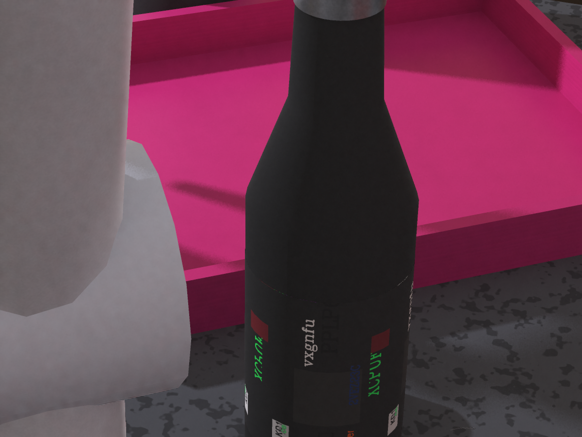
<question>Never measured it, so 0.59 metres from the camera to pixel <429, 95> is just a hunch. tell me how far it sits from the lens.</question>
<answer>0.902 metres</answer>
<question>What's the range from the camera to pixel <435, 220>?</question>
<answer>0.802 metres</answer>
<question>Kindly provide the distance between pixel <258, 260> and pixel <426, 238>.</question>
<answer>0.194 metres</answer>
